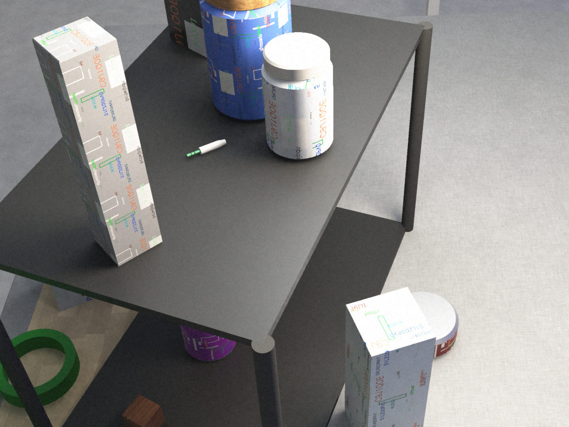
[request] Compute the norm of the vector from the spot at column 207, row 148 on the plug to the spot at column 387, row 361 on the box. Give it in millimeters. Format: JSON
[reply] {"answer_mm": 266}
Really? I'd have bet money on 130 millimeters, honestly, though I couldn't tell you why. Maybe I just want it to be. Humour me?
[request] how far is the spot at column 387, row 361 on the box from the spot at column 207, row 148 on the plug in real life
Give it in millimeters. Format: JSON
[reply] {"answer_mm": 266}
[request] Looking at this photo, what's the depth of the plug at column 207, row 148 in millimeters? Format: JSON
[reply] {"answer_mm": 732}
